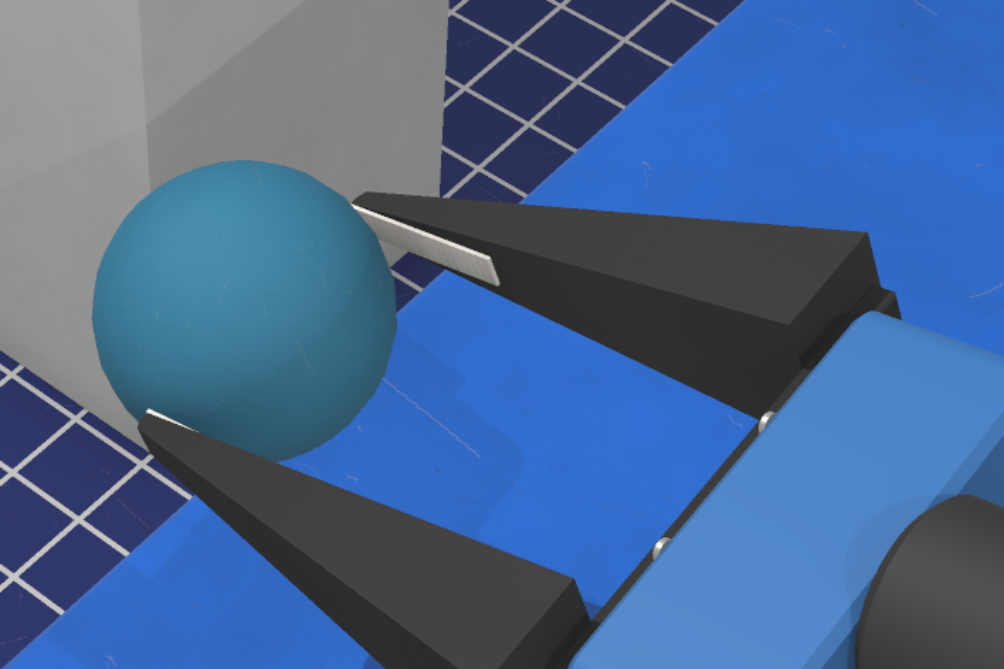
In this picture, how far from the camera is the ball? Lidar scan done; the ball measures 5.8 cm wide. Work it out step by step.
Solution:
True size = 5.8 cm (as stated)
Opposite edges: (101, 261), (391, 346)
Size in the image = √((391 − 101)² + (346 − 261)²) = 302 px
Focal length ≈ 2730 px
Distance from the camera = focal length × true size ÷ size in the image = 2730 × 5.8 ÷ 302 = 52.4 cm
